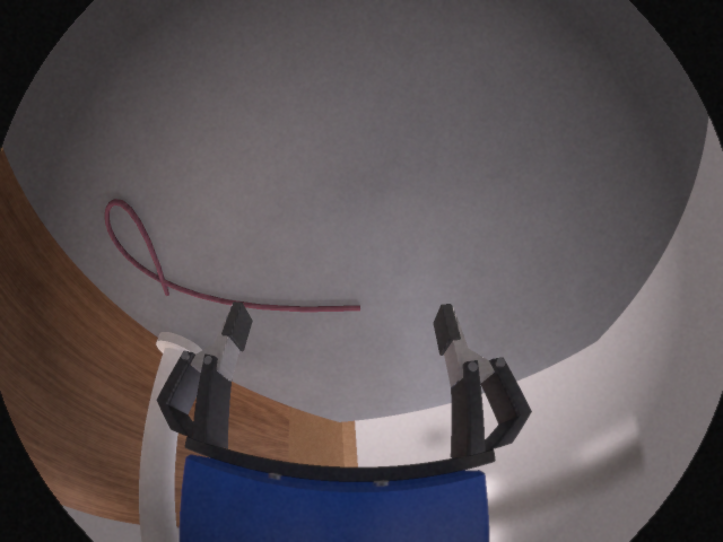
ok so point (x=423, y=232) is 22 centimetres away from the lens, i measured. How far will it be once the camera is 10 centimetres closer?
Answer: Going by the figure you gave, it's 12 centimetres.
